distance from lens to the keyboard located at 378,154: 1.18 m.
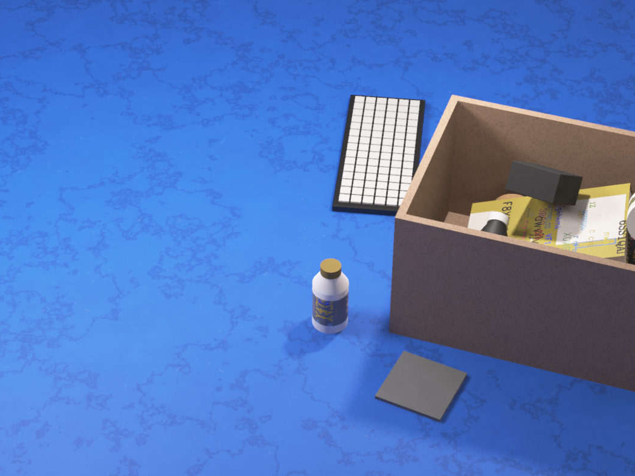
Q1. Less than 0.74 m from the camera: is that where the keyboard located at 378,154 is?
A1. no

